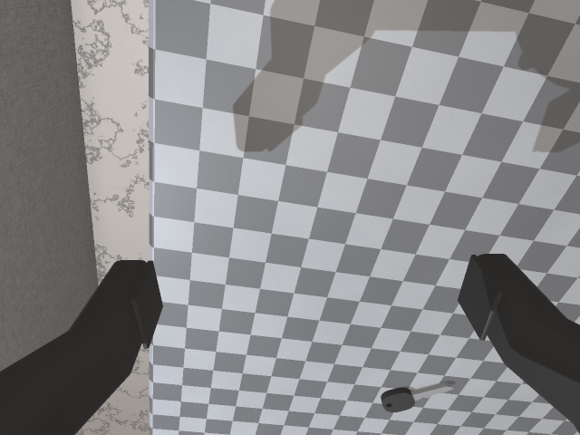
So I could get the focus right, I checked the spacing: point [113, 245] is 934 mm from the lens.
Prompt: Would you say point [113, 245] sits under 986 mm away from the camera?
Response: yes

